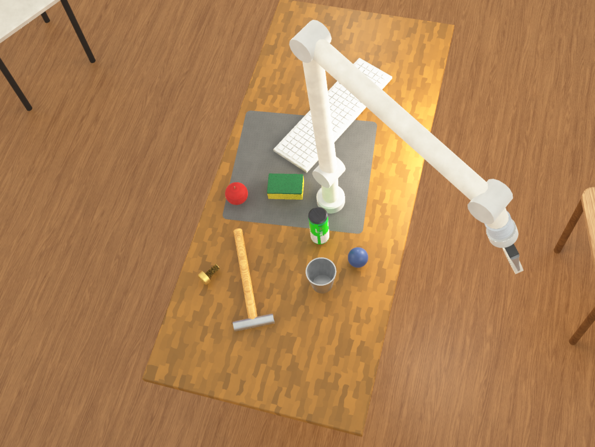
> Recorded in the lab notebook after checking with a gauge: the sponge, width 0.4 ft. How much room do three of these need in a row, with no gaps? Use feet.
1.2 ft
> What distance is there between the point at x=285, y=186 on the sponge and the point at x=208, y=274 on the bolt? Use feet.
roughly 1.3 ft
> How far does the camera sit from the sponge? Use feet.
roughly 8.5 ft
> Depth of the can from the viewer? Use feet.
roughly 7.9 ft
